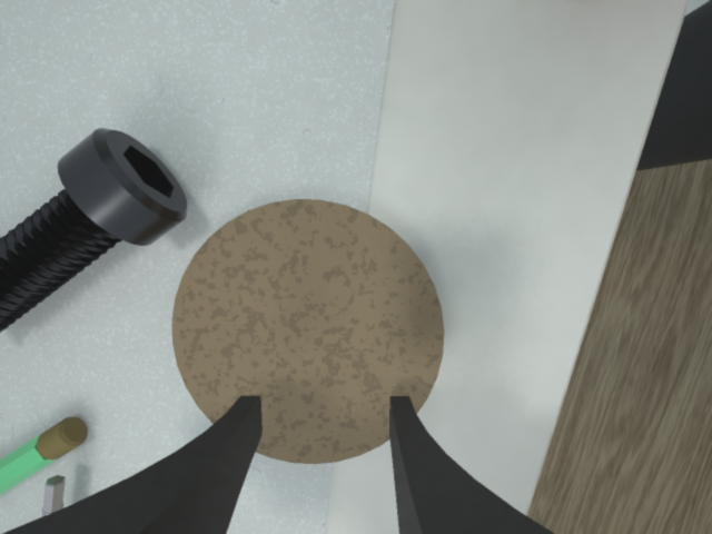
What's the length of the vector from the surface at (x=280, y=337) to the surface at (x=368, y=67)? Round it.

about 3 in

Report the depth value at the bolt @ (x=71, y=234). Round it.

about 4 in

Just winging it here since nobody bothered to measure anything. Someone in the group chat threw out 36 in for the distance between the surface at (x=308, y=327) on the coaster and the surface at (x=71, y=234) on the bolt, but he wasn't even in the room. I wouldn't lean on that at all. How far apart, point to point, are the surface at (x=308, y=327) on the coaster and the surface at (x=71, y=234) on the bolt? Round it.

about 3 in

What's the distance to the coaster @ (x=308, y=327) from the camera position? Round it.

about 5 in

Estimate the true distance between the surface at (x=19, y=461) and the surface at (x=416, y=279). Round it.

about 6 in

